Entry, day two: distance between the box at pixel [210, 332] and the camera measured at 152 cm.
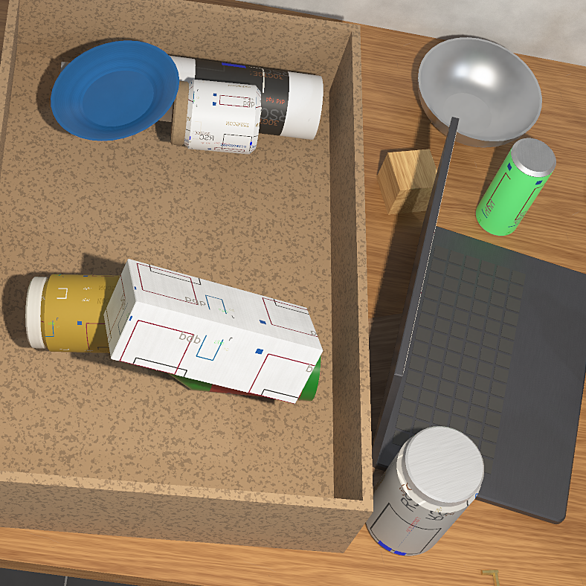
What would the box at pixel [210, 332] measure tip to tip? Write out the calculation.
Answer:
Distance ≈ 152.0 cm (your figure)
Opposite edges: (107, 305), (316, 362)
Span in pixels = sqrt((316 - 107)^2 + (362 - 305)^2) = 217 px
Focal length ≈ 1400 px
Physical span = distance * span in pixels / focal length = 152.0 * 217 / 1400 = 23.6 cm
